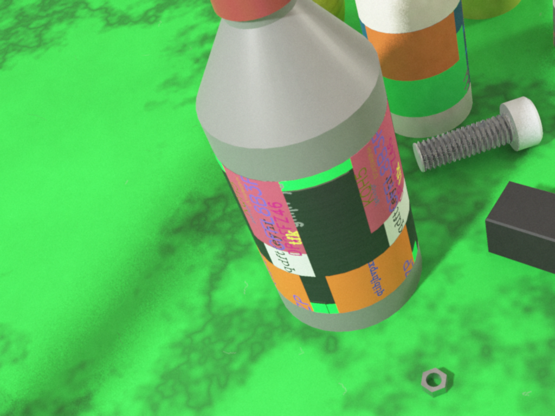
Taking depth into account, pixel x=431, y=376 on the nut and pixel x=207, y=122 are 13.9 cm apart.
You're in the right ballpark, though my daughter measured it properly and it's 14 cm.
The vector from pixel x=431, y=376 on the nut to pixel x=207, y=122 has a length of 14 cm.
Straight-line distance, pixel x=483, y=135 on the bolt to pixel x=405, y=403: 14.2 cm.
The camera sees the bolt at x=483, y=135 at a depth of 37.8 cm.
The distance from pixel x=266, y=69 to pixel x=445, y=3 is 14 cm.
